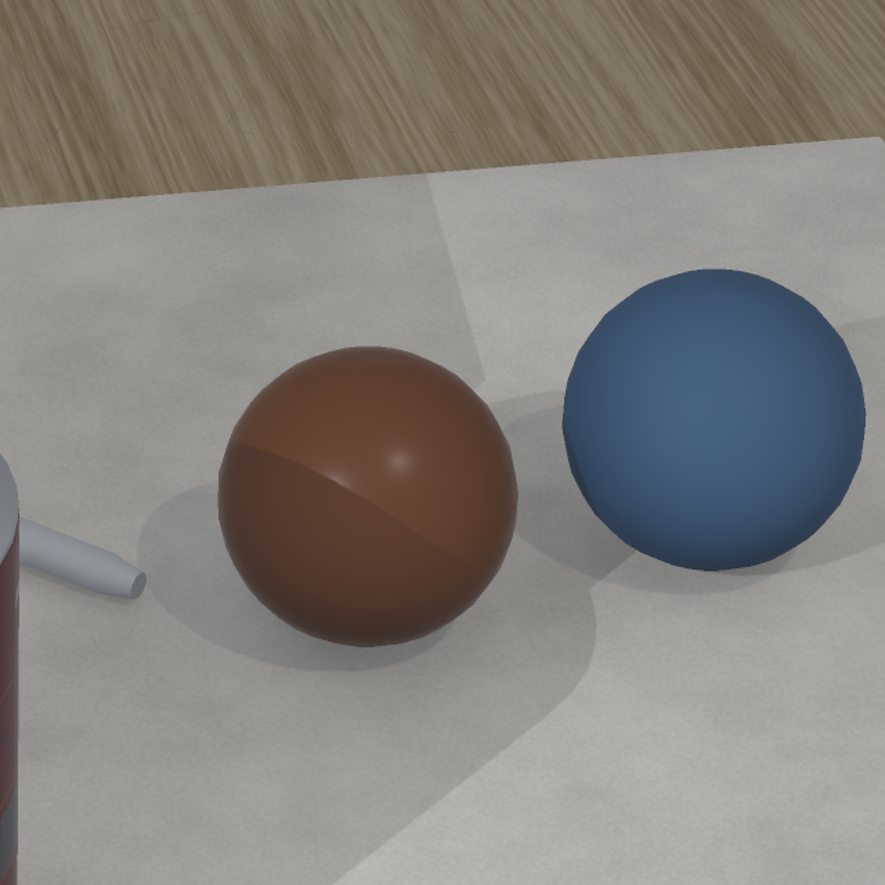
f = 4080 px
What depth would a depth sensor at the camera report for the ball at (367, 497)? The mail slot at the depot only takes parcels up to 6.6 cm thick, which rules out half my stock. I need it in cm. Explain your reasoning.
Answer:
True size ≈ 5.3 cm
Opposite edges: (226, 449), (509, 544)
Size in the image = sqrt((509 - 226)^2 + (544 - 449)^2) = 299 px
Distance from the camera = focal length * true size / size in the image = 4080 * 5.3 / 299 = 72.3 cm
